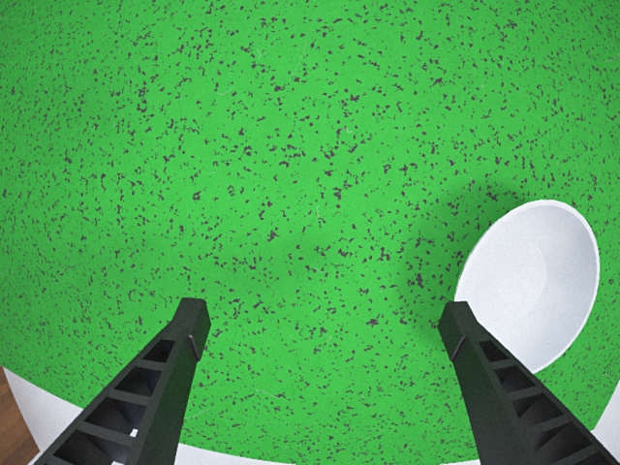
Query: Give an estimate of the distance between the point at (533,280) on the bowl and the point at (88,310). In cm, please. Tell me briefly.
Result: Somewhere around 32.7 cm.
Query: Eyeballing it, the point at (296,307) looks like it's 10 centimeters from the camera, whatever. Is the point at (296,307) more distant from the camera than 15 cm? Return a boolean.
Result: True
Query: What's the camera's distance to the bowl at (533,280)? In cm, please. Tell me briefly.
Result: 17.4 cm, roughly.
